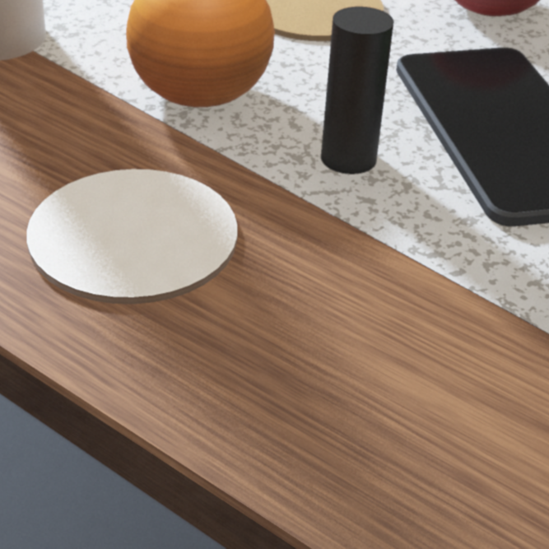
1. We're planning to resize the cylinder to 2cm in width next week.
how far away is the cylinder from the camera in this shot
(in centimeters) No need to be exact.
50cm
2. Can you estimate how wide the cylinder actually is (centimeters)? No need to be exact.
3cm
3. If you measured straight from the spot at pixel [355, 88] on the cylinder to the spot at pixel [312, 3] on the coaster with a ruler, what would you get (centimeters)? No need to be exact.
19cm
